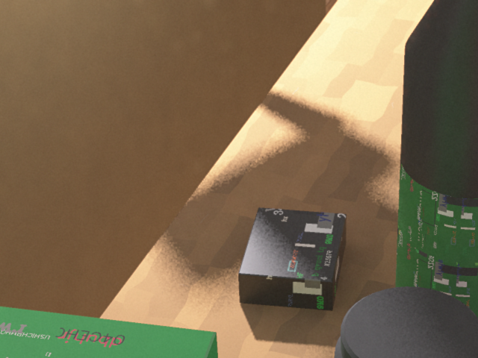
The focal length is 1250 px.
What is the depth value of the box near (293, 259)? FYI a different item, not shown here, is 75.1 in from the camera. Around 35.9 in
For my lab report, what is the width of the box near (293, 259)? Around 2.8 in
